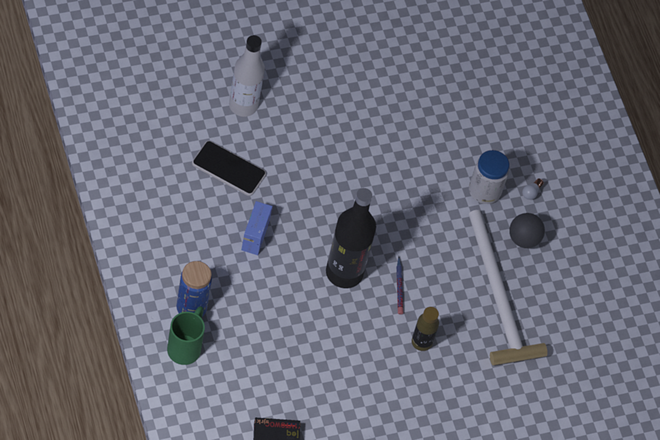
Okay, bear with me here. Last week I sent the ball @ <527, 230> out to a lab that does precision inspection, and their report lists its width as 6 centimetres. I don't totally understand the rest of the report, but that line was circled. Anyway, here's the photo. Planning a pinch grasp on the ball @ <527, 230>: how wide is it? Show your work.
Actual span ≈ 6.0 cm (from the question)
Answer: 6.0 cm
